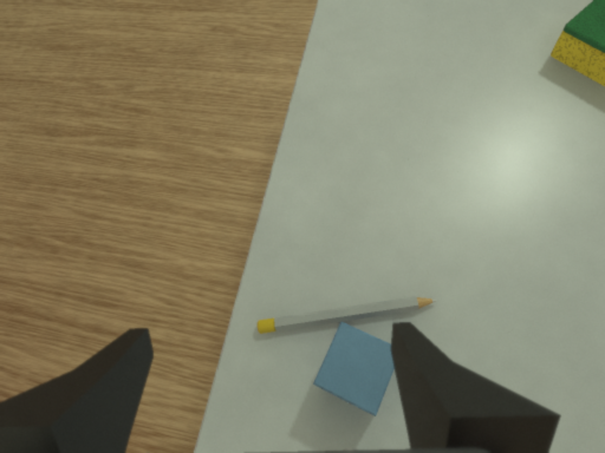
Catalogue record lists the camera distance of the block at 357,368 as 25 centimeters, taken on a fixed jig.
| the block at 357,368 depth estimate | 25 centimeters |
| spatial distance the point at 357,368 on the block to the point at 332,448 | 6.5 centimeters |
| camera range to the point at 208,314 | 117.6 centimeters |
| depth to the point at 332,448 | 27.2 centimeters |
